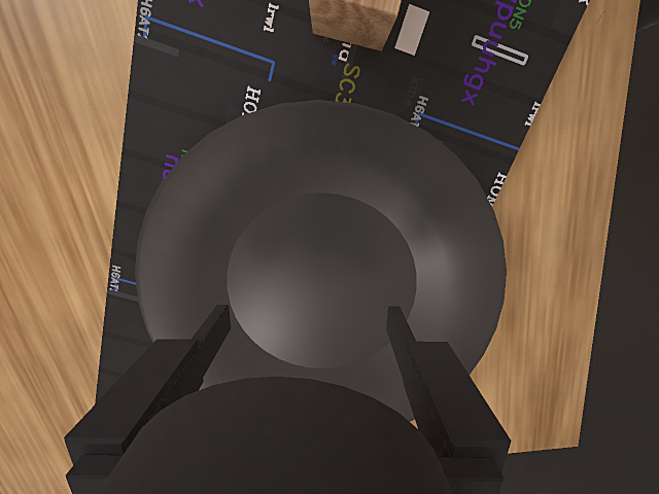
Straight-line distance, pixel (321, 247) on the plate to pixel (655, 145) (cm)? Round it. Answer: Roughly 157cm
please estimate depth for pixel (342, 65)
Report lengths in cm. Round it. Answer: Roughly 16cm
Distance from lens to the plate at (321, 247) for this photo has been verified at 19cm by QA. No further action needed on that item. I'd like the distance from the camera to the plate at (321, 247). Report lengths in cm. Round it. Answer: 19cm
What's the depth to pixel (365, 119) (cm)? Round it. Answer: Roughly 15cm
